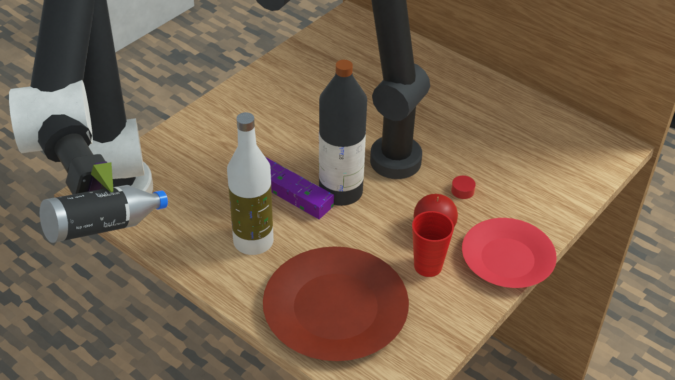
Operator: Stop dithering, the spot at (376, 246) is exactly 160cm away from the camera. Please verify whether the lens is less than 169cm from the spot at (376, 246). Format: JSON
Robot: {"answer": true}
